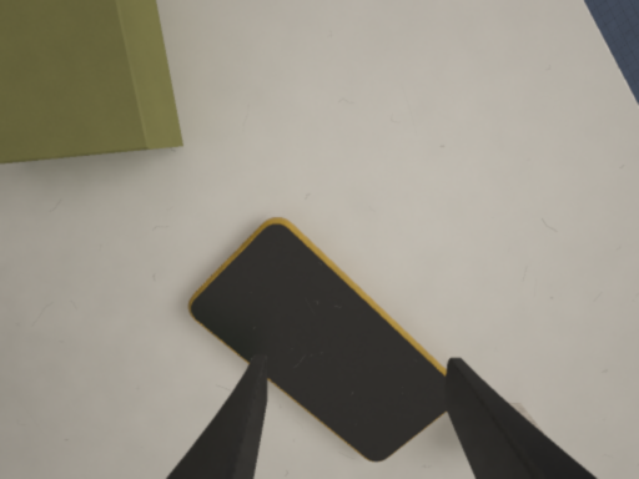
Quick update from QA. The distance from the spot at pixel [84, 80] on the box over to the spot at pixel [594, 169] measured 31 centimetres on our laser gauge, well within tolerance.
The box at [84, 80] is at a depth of 18 centimetres.
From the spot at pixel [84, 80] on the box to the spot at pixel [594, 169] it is 31 centimetres.
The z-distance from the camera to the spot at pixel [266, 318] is 26 centimetres.
